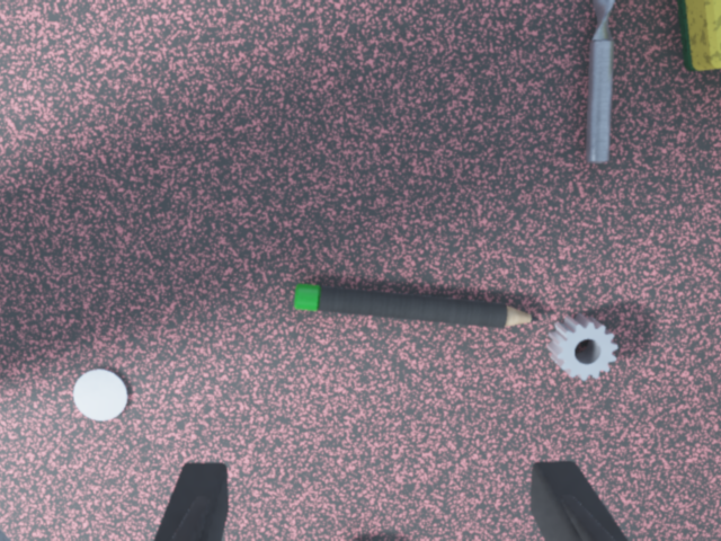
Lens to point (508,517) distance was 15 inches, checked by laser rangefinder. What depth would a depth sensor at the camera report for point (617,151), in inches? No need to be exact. 14 inches
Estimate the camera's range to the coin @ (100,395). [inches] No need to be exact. 14 inches
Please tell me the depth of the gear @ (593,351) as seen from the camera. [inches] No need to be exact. 14 inches
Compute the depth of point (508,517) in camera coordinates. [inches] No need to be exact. 15 inches
